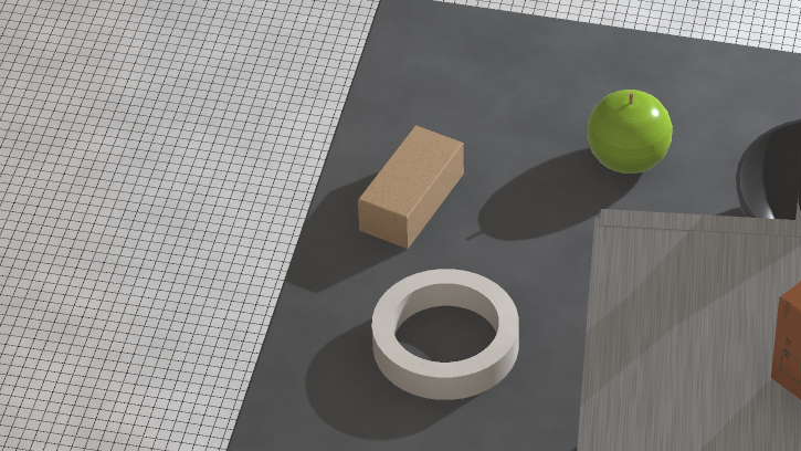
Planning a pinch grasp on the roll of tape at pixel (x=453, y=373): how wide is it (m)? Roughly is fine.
roughly 0.1 meters

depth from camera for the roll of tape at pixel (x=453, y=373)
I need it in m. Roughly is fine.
roughly 2.1 meters

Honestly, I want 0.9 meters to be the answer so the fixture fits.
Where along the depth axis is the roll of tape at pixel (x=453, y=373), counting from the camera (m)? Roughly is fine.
roughly 2.1 meters

